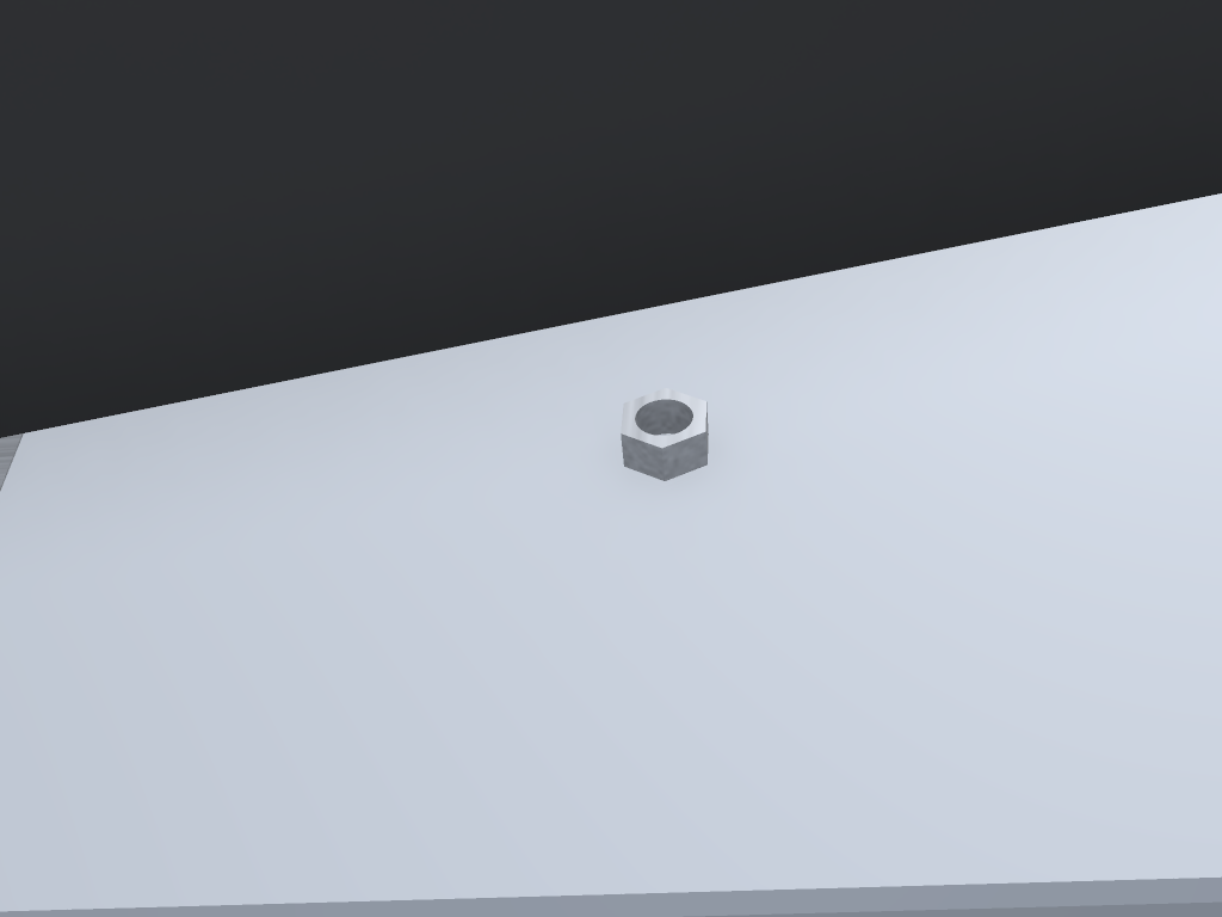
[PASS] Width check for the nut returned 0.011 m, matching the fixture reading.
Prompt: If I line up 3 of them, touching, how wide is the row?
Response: 0.033 m

